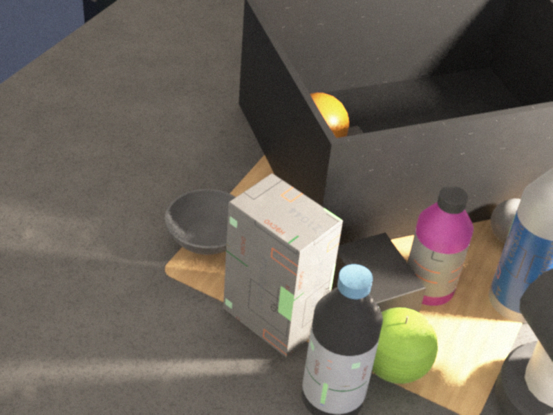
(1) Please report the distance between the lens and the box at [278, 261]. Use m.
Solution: 0.916 metres
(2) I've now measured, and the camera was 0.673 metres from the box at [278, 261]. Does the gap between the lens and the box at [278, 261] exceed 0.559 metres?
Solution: yes
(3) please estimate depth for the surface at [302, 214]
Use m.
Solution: 0.676 metres
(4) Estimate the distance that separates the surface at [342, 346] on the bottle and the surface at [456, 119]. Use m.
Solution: 0.233 metres
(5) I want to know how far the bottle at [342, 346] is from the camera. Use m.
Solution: 0.632 metres
